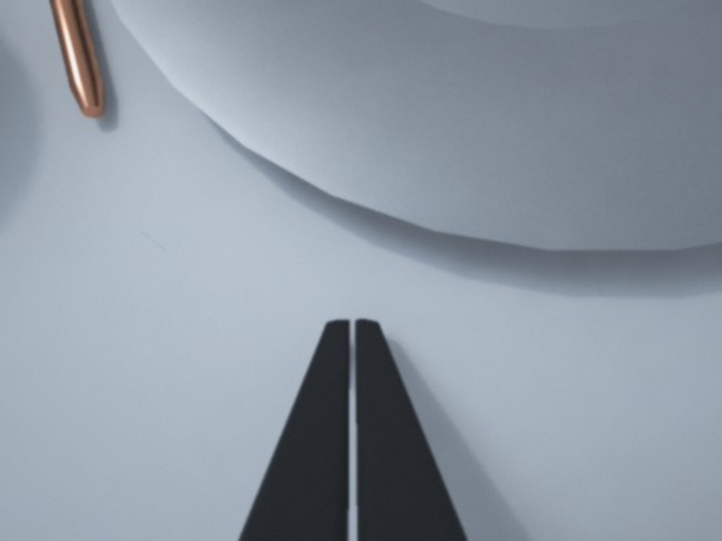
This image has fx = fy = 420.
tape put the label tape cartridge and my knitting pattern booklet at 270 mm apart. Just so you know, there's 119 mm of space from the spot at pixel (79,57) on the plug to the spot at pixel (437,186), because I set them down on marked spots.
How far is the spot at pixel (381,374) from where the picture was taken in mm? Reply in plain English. The depth of the spot at pixel (381,374) is 92 mm.
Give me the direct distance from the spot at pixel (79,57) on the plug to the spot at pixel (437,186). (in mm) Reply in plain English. The spot at pixel (79,57) on the plug and the spot at pixel (437,186) are 119 mm apart.
